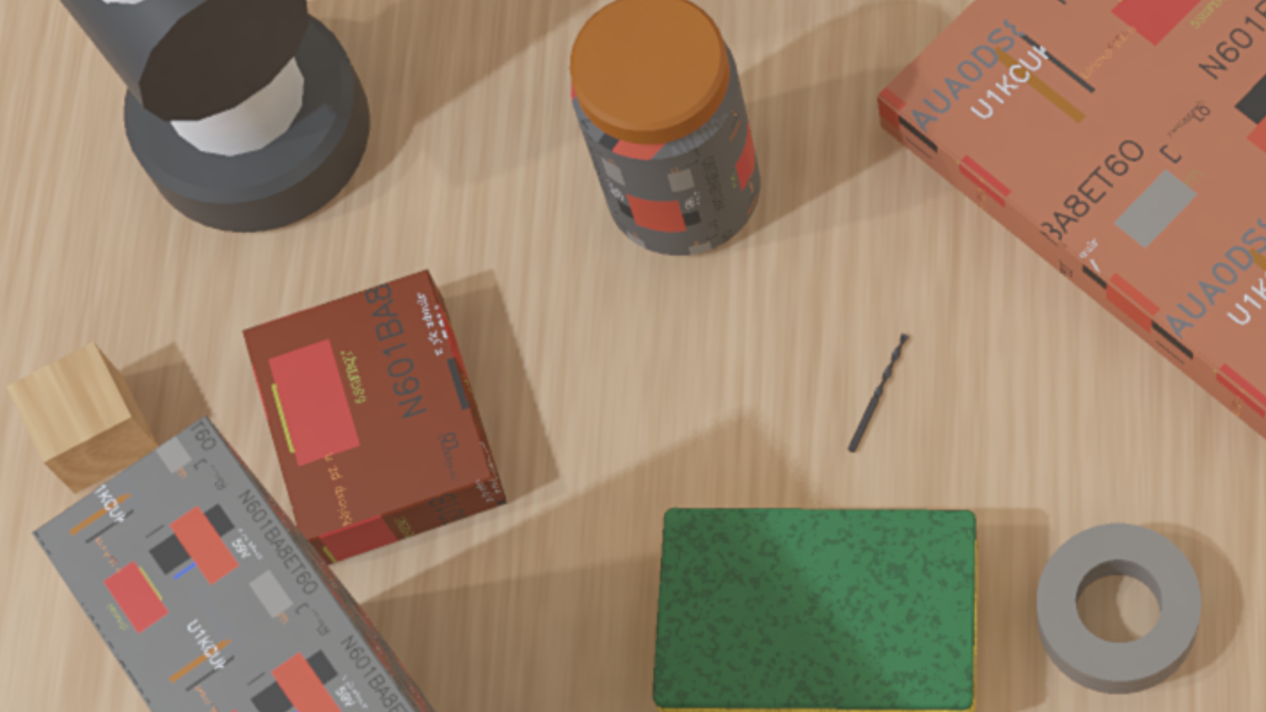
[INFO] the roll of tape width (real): 2.3 in
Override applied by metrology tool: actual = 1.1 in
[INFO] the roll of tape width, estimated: 1.1 in
